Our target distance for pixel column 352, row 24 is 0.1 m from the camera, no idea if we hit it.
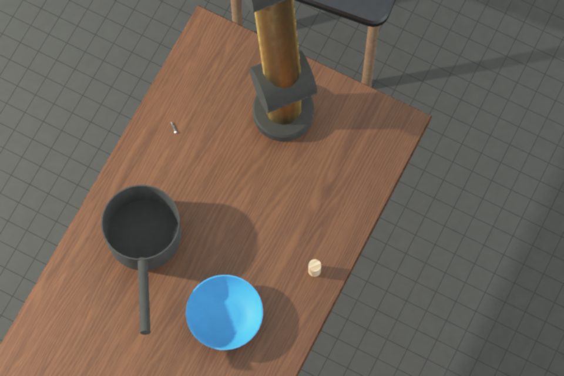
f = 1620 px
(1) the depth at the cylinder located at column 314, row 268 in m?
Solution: 3.5
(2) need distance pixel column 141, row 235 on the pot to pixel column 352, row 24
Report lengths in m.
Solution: 1.2
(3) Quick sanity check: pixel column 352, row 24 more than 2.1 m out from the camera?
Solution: Yep
